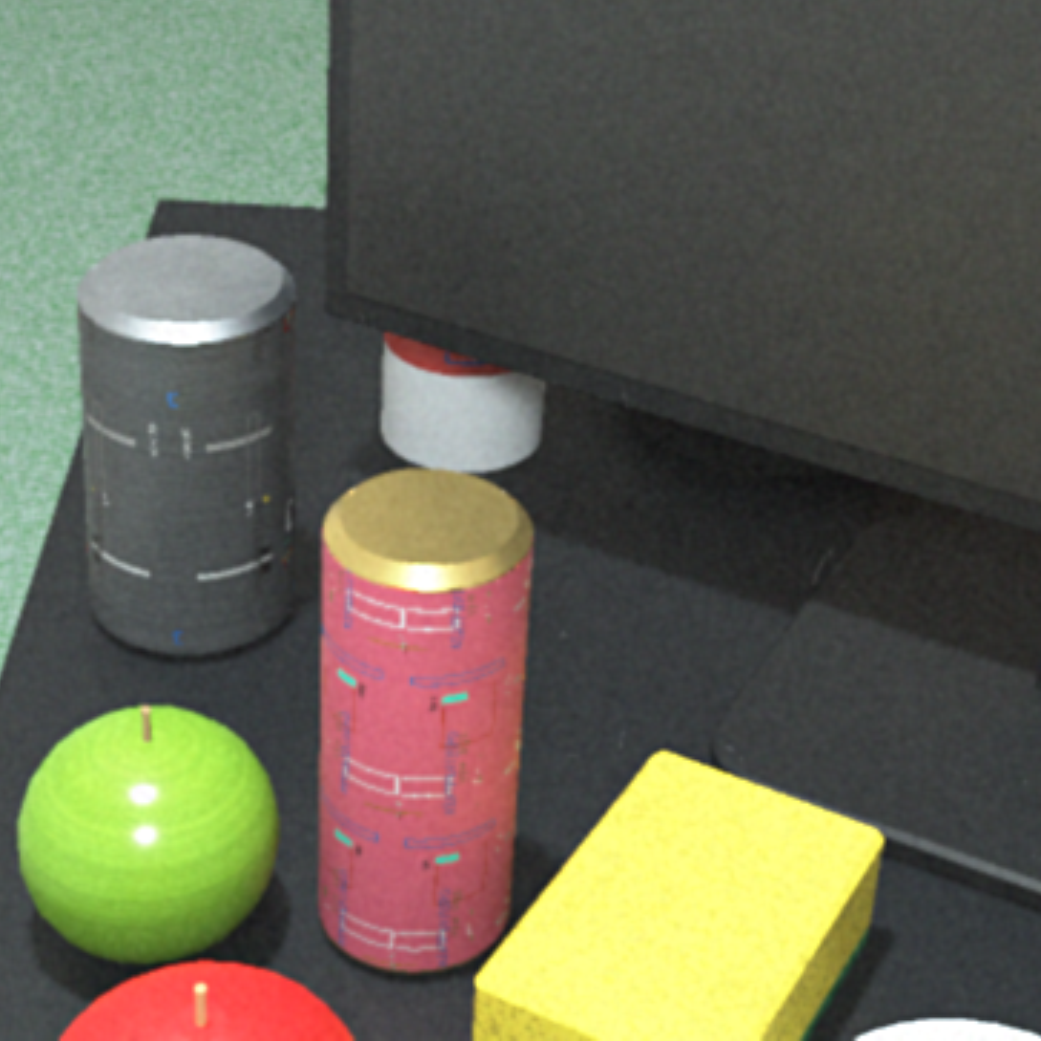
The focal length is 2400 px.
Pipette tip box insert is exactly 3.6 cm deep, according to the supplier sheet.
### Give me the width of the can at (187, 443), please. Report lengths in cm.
6.4 centimeters.

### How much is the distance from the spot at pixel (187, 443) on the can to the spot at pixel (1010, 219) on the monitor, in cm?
25.4 centimeters.

